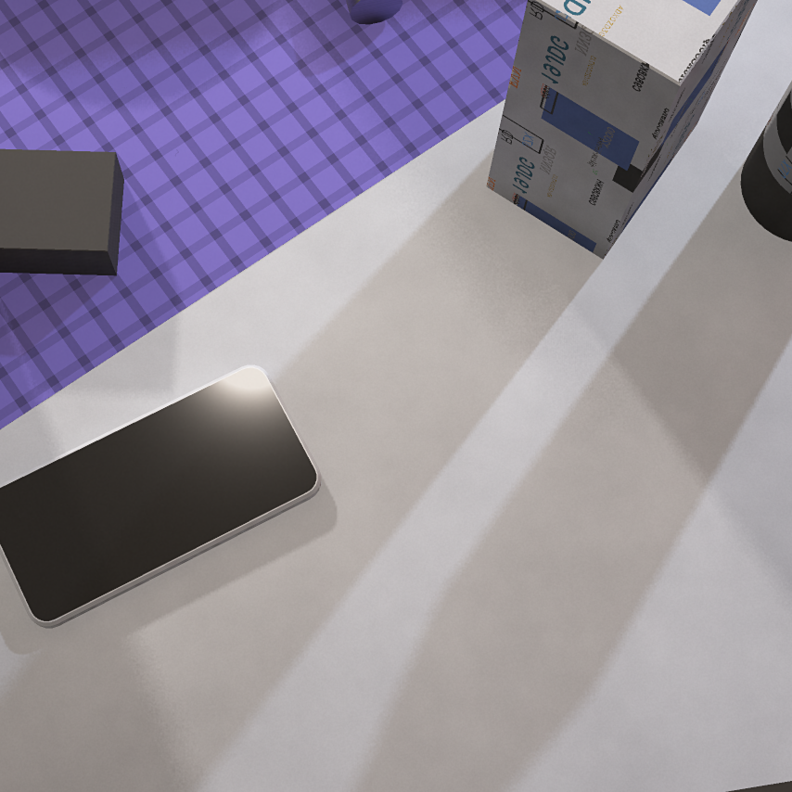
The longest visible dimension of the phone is 14.1 cm.
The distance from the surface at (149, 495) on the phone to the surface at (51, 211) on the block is 13.8 cm.
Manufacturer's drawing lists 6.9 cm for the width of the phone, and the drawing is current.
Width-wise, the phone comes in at 6.9 cm.
